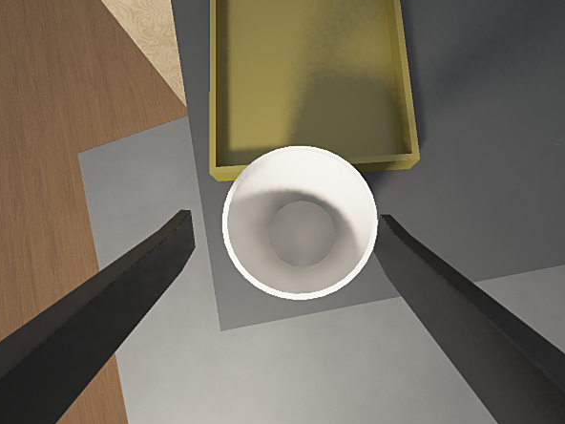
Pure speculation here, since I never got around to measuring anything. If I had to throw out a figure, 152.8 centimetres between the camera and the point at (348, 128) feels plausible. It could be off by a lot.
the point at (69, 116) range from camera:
121.1 centimetres
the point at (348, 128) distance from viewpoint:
26.6 centimetres
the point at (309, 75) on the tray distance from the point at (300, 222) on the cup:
14.4 centimetres
